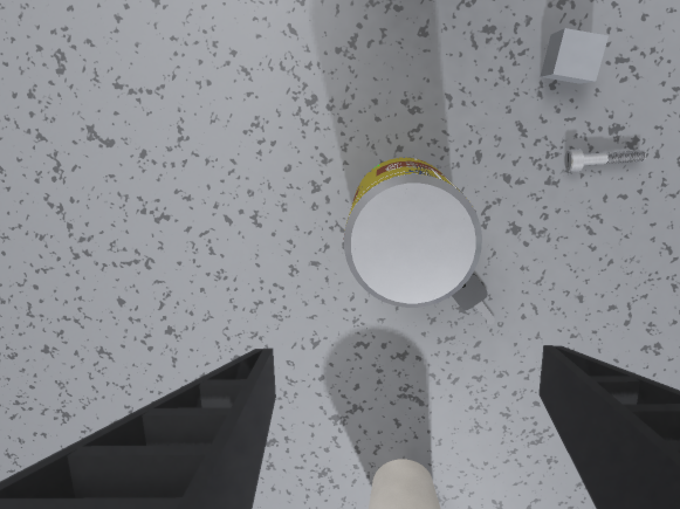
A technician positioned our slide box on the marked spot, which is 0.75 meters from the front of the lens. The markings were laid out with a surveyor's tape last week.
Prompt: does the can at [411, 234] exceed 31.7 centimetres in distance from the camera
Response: No.

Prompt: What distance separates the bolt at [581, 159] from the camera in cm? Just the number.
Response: 34.4

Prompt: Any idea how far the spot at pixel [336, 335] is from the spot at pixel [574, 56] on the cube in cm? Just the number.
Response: 25.6

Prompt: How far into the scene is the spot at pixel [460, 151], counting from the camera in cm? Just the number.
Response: 36.3

